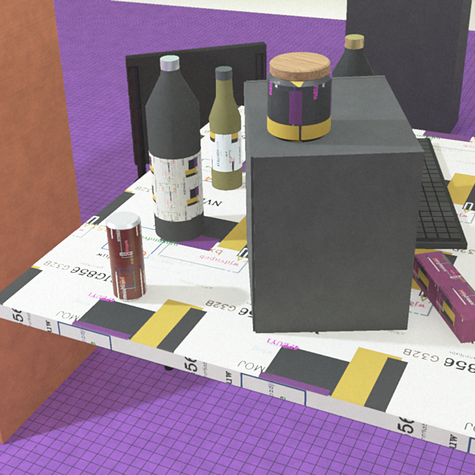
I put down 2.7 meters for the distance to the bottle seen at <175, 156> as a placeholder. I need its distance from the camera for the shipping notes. 1.39 meters.
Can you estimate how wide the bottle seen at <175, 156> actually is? 0.08 meters.
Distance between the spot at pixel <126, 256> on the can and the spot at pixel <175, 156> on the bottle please 0.21 meters.
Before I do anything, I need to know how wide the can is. 0.05 meters.
